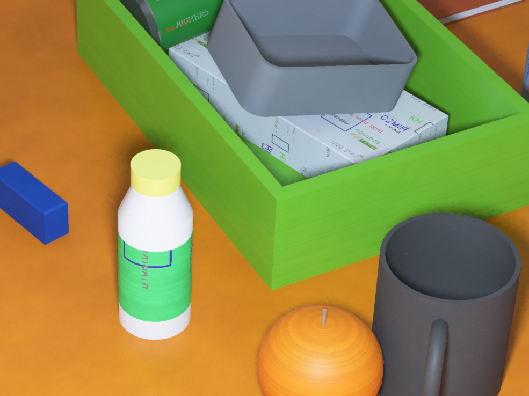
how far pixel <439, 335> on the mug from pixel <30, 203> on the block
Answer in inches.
12.2 inches
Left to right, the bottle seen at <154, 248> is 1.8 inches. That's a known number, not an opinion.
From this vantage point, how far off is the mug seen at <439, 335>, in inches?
44.1 inches
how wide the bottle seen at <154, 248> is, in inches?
1.8 inches
